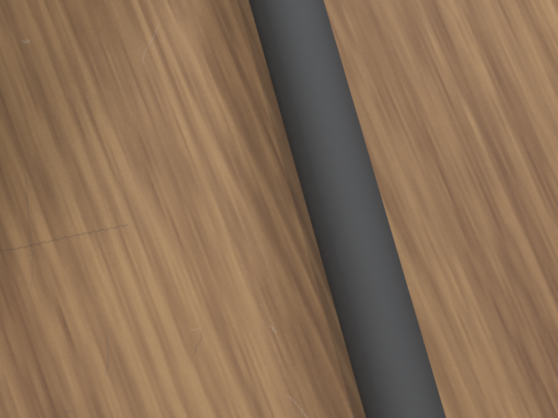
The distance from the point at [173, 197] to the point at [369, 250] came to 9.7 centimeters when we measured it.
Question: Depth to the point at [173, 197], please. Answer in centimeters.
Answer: 74.8 centimeters

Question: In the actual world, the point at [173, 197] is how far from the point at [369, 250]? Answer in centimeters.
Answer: 9.7 centimeters

